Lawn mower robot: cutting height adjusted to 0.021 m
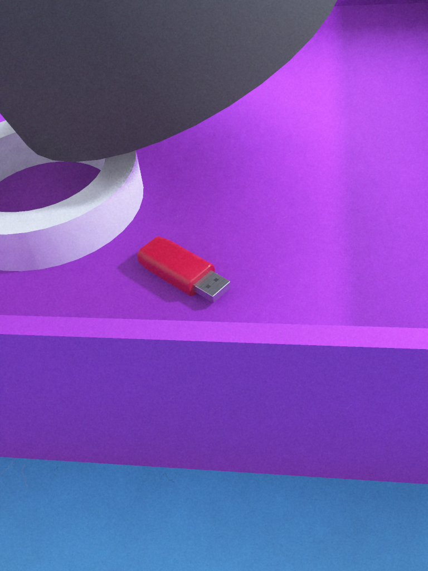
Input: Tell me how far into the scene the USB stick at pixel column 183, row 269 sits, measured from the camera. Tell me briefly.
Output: Maybe 0.295 m.
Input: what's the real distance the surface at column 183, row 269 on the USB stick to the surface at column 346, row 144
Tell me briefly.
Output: Around 0.138 m.
